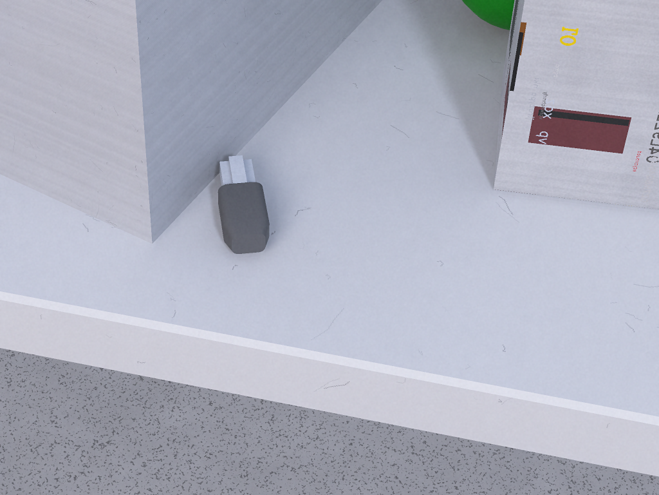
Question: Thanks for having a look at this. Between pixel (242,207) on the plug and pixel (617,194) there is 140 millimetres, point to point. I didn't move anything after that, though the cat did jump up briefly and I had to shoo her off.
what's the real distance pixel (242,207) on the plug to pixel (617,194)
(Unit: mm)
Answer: I'll go with the given 140 millimetres.

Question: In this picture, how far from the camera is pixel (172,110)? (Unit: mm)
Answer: It's 493 millimetres away.

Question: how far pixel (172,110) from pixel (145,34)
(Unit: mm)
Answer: Straight line: 42 millimetres.

